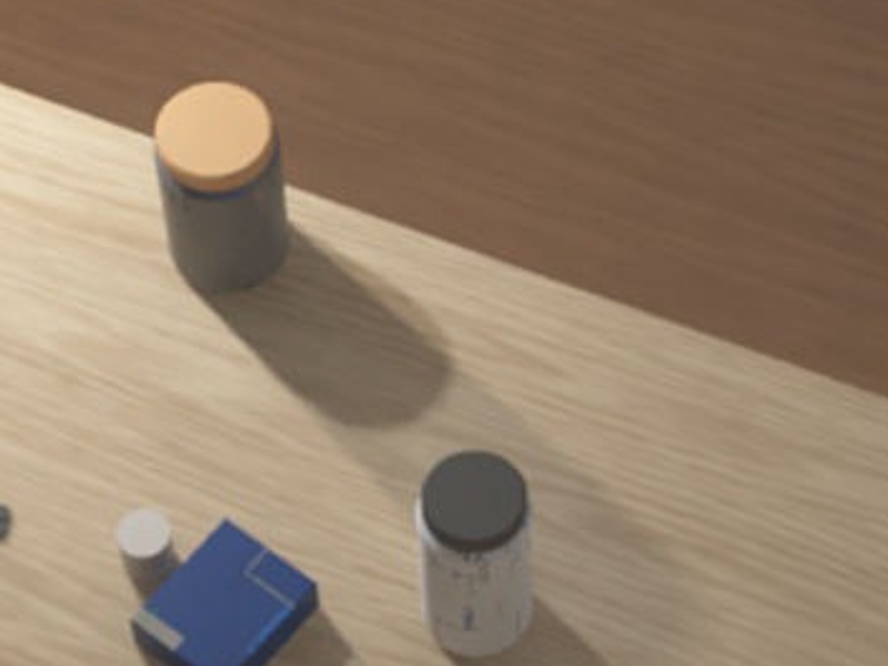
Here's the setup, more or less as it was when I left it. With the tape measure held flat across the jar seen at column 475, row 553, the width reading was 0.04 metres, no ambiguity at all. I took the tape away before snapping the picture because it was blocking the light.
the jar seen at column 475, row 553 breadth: 0.04 metres
